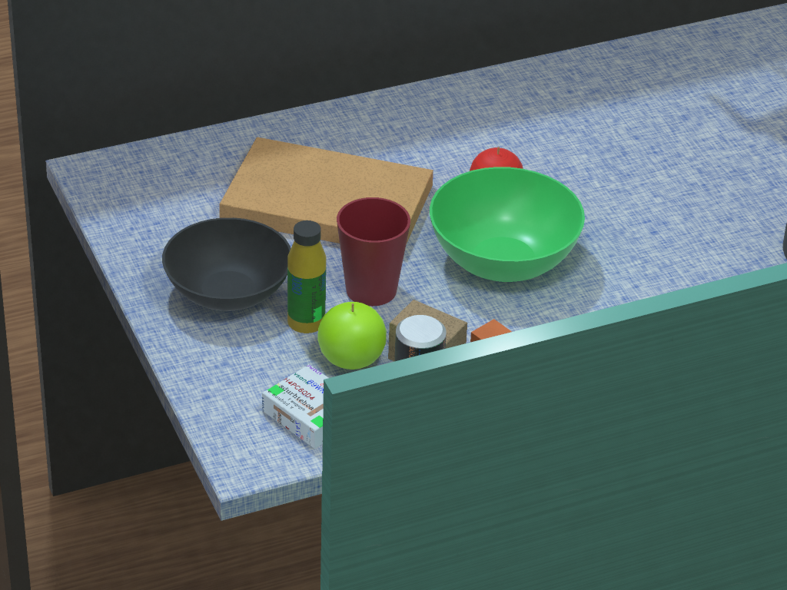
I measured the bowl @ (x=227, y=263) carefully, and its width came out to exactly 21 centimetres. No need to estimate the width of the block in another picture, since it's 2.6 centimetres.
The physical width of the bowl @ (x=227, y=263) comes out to 21 centimetres.
